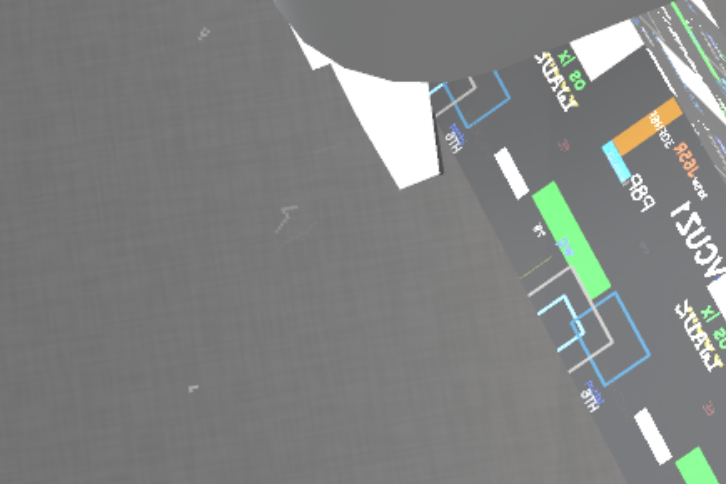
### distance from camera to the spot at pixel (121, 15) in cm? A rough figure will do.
82 cm

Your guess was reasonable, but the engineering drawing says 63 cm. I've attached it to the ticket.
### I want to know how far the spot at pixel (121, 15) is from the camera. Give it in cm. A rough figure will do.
63 cm

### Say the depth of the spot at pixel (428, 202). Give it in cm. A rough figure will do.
61 cm

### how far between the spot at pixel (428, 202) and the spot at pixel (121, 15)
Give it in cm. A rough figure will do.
7 cm

